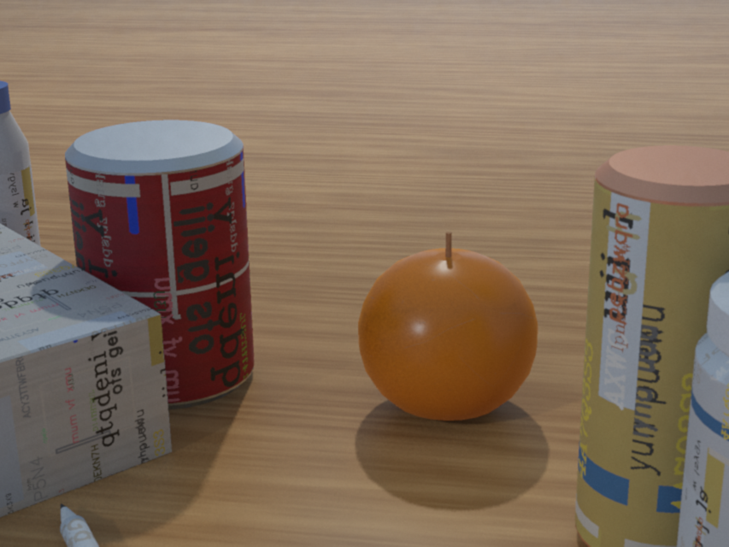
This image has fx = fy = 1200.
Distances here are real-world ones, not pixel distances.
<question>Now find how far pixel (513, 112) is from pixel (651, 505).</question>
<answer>0.656 m.</answer>
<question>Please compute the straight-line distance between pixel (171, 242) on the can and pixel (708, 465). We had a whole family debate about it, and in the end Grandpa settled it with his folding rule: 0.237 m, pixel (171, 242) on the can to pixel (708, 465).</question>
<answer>0.237 m.</answer>
